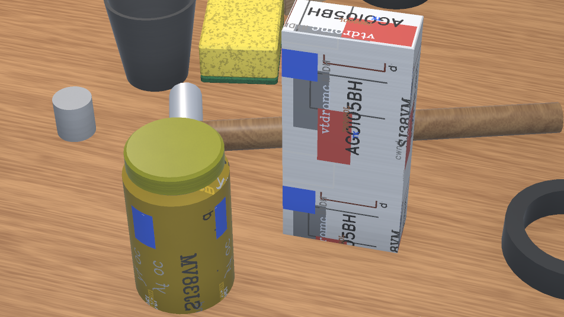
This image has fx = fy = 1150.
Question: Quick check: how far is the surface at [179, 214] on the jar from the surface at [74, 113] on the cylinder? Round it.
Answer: Measured point to point, the surface at [179, 214] on the jar and the surface at [74, 113] on the cylinder are 23 centimetres apart.

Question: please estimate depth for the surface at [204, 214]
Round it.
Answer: The camera is separated from the surface at [204, 214] by 72 centimetres.

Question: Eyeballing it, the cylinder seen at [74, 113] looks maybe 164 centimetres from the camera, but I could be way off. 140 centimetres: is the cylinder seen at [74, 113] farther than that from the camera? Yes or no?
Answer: no

